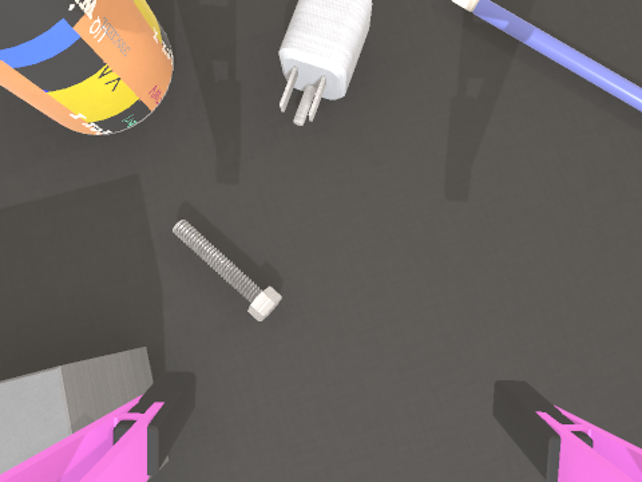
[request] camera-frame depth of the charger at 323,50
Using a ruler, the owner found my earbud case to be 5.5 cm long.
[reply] 18.7 cm.
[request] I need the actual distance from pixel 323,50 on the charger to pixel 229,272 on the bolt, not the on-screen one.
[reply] 9.8 cm.
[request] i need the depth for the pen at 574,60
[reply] 21.1 cm.
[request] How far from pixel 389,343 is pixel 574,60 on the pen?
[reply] 15 cm.
